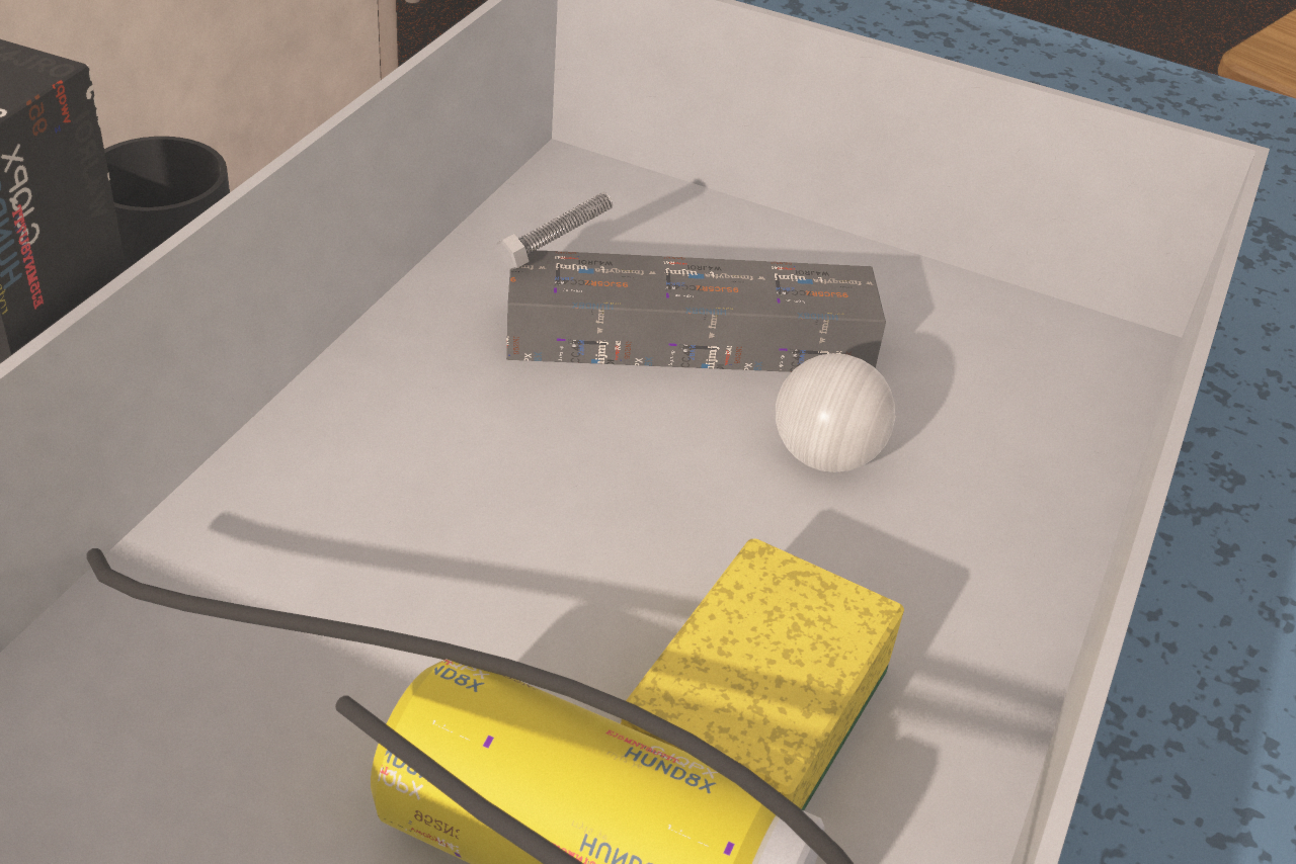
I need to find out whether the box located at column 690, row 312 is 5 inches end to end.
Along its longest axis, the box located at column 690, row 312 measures 7 inches.
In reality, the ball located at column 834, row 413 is 2 inches wide.
